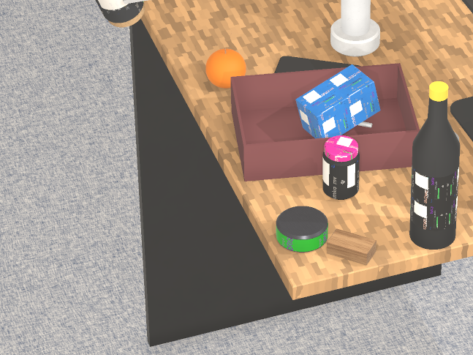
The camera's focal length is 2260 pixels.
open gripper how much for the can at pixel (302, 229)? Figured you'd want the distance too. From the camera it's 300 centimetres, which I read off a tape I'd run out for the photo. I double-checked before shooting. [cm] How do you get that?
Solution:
Distance = 300.0 cm (from the question)
Edge pixels: (276, 229), (327, 229)
Apparent span = 327 - 276 = 51 px
True span = distance * apparent span / focal length = 300.0 * 51 / 2260 = 6.8 cm
